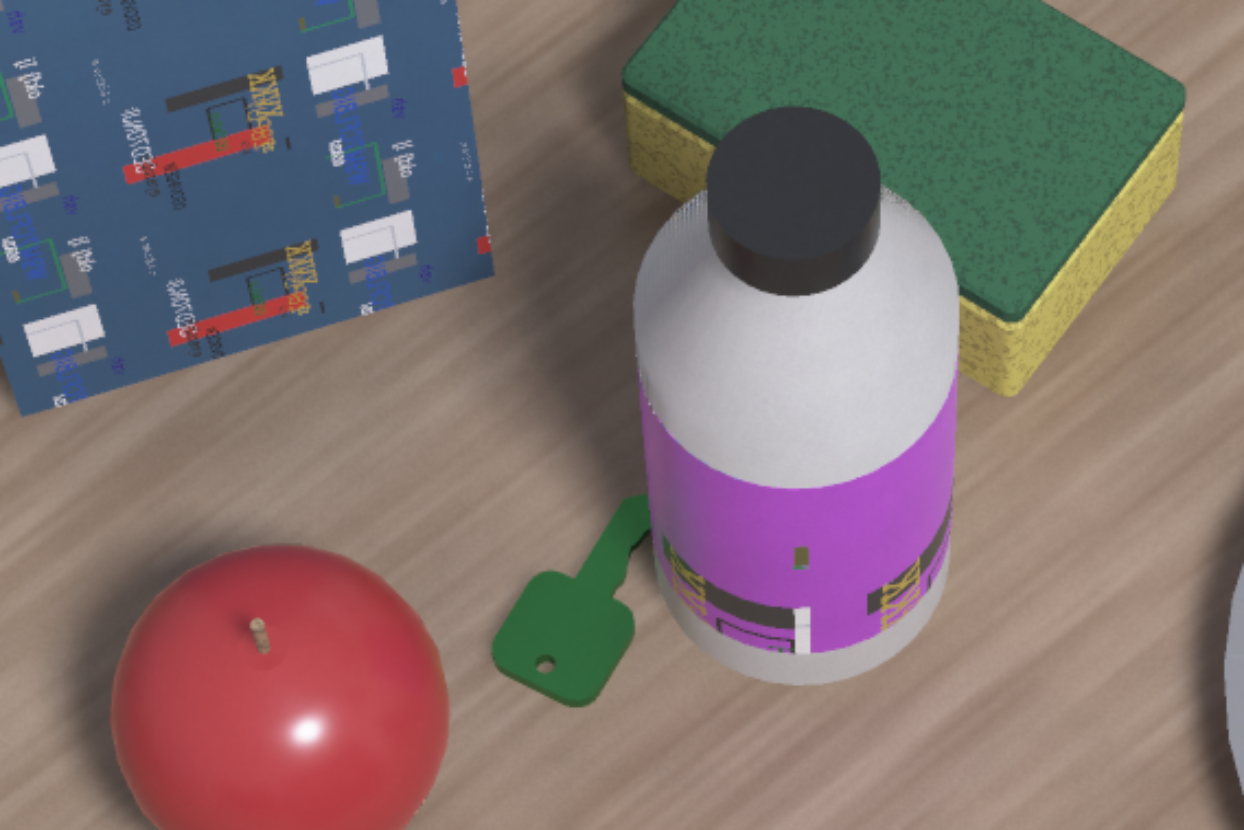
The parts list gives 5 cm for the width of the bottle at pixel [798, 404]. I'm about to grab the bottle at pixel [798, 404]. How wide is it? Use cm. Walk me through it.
True size = 5.0 cm, as given
So the width is 5.0 cm.
